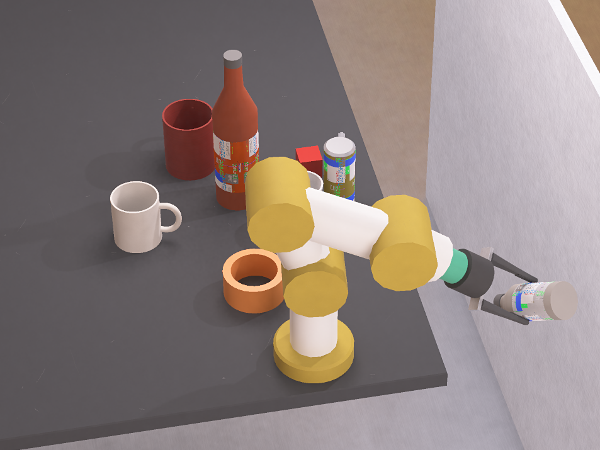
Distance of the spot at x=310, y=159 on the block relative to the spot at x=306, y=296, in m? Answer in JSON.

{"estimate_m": 0.51}

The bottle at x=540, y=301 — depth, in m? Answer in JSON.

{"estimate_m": 2.69}

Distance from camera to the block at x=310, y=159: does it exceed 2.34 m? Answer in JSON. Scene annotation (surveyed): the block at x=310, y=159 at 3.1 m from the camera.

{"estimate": true}

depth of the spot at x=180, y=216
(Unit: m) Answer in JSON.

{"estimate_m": 2.97}

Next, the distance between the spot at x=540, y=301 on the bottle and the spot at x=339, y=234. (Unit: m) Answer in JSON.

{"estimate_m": 0.35}

